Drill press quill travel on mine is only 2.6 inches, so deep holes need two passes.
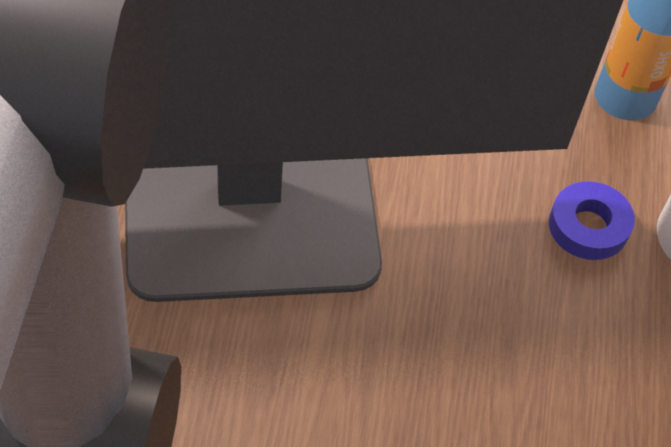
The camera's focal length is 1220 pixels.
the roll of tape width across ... 2.8 inches
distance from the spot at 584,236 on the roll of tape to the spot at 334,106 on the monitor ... 10.3 inches
